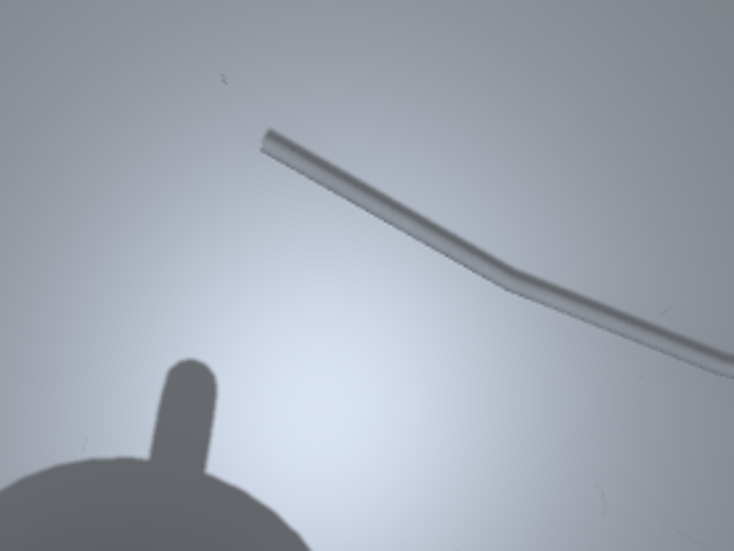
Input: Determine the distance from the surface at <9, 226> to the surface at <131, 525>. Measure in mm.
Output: Approx. 71 millimeters
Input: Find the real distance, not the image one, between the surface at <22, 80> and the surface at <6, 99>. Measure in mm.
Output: Approx. 5 millimeters
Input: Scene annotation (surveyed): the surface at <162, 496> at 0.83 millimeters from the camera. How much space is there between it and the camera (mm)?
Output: That 0.83 millimeters doesn't fit this picture. I'd estimate 261 millimeters.
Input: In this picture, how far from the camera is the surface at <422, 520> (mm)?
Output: Approx. 260 millimeters
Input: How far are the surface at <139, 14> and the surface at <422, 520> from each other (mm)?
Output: Approx. 121 millimeters
